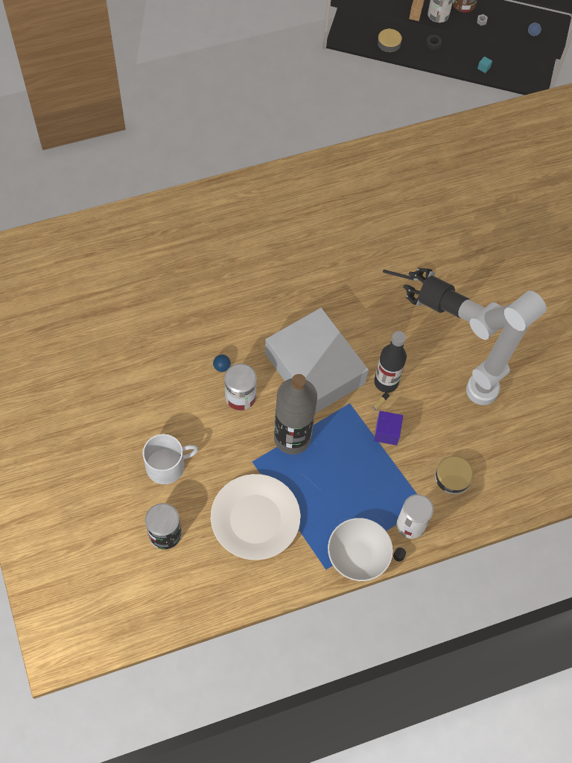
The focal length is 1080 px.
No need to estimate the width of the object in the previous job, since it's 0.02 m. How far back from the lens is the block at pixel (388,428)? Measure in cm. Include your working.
Real size ~ 5.5 cm
Edges: (376, 425), (400, 430)
Apparent size = sqrt((400 - 376)**2 + (430 - 425)**2) = 25 px
Distance = focal length * real size / apparent size = 1080 * 5.5 / 25 = 237.6 cm
